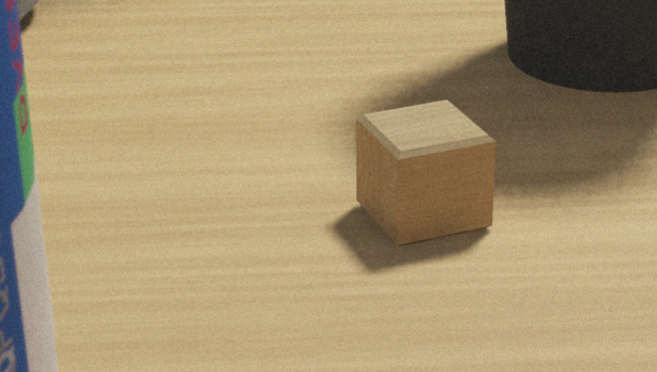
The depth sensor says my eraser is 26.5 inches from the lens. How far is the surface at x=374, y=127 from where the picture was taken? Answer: 12.6 inches.
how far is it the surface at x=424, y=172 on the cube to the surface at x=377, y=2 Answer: 5.8 inches.
